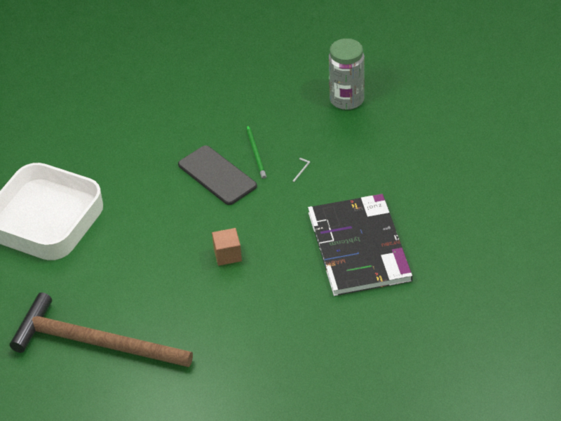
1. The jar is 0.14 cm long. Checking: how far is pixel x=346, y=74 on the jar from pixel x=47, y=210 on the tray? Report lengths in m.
0.6 meters
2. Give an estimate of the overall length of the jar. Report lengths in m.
It looks closer to 0.14 meters, so I'd double-check that 0.14 cm.
